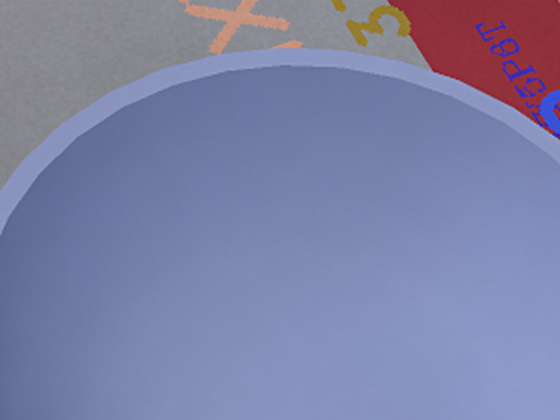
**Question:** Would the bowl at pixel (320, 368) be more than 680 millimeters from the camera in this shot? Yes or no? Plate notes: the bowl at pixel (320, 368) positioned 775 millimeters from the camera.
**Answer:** Yes.

